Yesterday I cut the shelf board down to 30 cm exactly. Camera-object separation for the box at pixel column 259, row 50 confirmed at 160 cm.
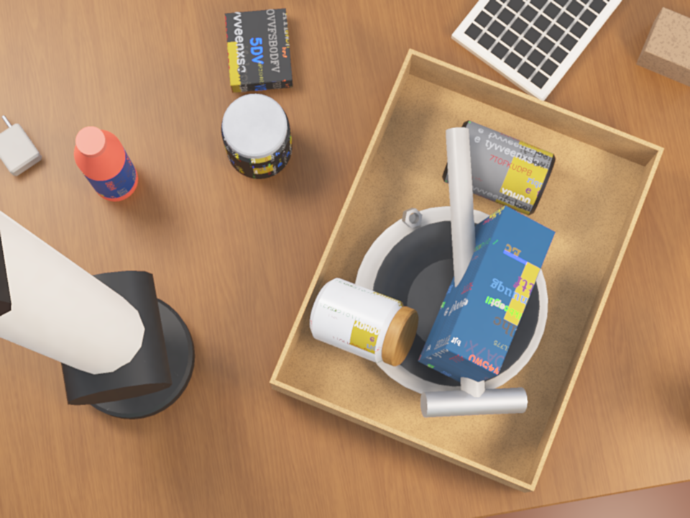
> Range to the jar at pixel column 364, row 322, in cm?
147
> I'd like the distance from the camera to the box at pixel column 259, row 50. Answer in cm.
160
